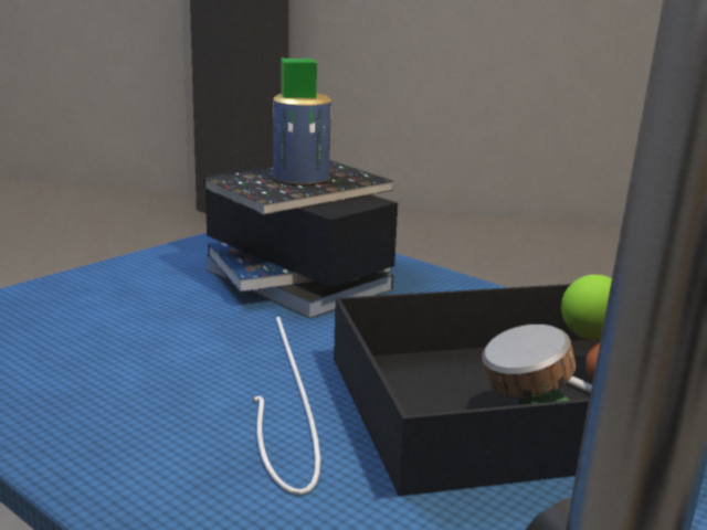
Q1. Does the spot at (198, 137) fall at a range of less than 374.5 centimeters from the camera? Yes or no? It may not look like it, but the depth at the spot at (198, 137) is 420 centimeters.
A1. No

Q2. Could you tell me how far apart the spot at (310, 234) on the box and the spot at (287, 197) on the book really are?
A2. Straight line: 6.1 centimeters.

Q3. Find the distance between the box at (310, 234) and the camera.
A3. Depth: 118.8 centimeters.

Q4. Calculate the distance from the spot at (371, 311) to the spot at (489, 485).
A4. 30 centimeters

